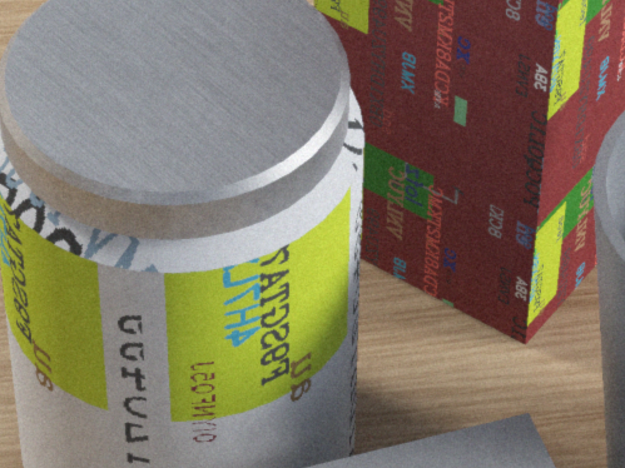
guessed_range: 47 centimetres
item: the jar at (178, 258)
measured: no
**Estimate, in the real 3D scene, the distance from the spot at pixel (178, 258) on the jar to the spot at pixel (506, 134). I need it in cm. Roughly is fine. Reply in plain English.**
Straight-line distance, the spot at pixel (178, 258) on the jar to the spot at pixel (506, 134): 13 centimetres.

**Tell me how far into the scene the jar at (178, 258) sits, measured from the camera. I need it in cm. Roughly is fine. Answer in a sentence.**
Seen from the camera, the jar at (178, 258) lies at a depth of 60 centimetres.

